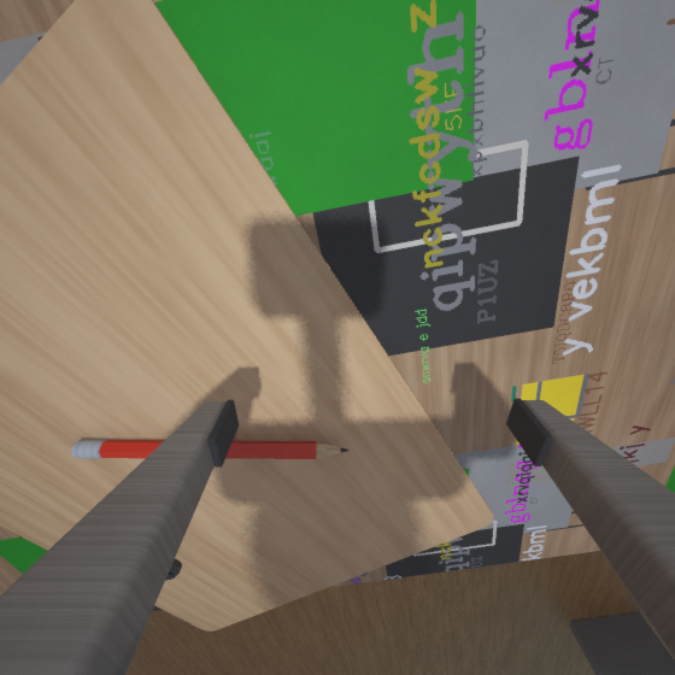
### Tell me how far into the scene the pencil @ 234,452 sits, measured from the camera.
About 157 millimeters.

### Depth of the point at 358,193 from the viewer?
About 115 millimeters.

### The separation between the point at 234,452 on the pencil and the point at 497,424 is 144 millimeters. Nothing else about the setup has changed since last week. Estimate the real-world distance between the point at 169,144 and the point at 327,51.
About 61 millimeters.

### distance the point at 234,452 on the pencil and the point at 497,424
144 millimeters.

